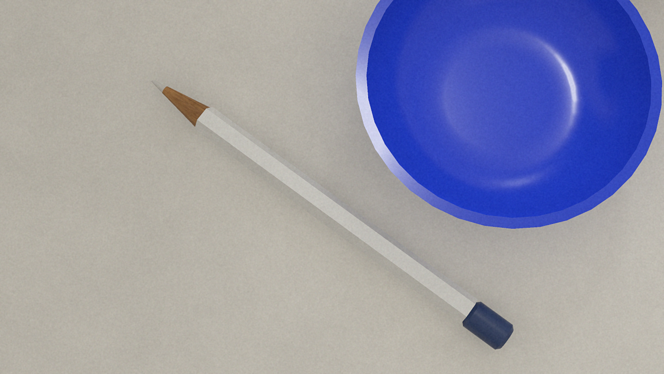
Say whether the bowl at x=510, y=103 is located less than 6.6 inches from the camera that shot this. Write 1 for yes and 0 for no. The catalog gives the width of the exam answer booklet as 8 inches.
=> 0
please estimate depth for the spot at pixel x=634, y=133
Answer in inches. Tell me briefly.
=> Along the camera's viewing axis, the spot at pixel x=634, y=133 is 9.9 inches out.
